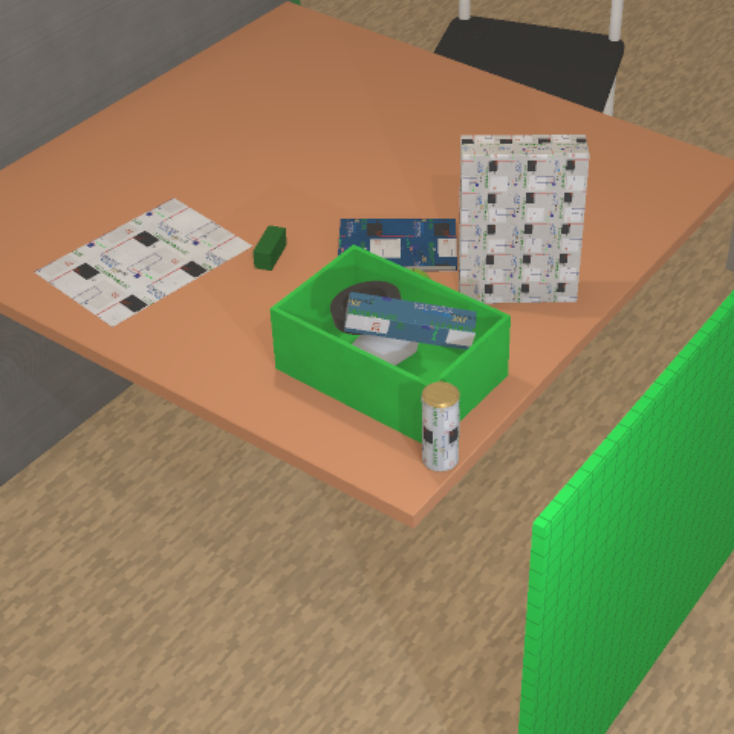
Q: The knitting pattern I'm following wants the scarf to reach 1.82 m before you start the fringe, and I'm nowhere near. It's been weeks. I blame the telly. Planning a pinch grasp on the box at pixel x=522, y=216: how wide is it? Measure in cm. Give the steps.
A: Distance from the camera ≈ 220.7 cm
Opposite edges: (459, 218), (583, 218)
Apparent size = 583 − 459 = 124 px
Focal length ≈ 1410 px
Physical size = distance from the camera × apparent size / focal length = 220.7 × 124 / 1410 = 19.4 cm
